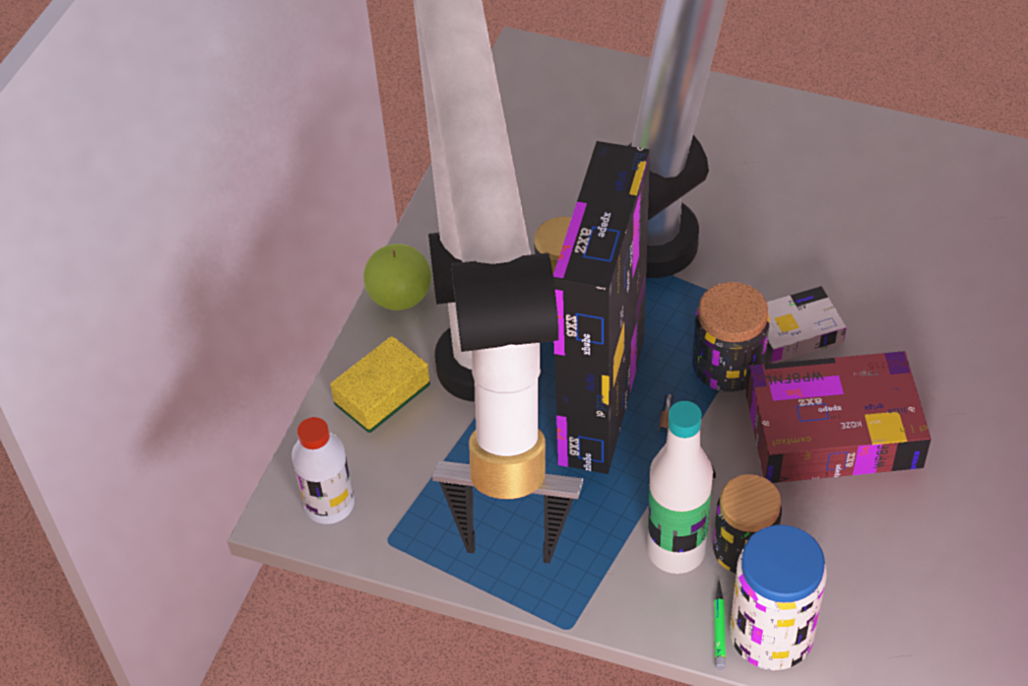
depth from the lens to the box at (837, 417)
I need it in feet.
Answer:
About 5.7 feet from the camera.
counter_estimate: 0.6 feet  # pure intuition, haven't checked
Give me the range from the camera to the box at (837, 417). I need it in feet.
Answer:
Close to 5.7 feet.
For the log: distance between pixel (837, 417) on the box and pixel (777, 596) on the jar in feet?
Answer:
Somewhere around 0.9 feet.
